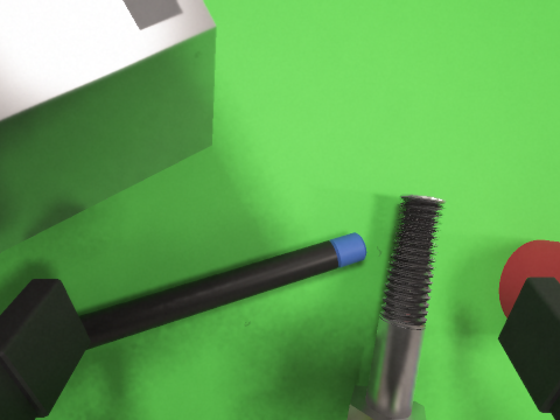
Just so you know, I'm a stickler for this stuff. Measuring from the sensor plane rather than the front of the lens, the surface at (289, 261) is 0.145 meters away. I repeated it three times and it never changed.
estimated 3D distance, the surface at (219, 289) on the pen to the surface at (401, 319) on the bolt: 0.076 meters.
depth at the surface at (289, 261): 0.145 meters.
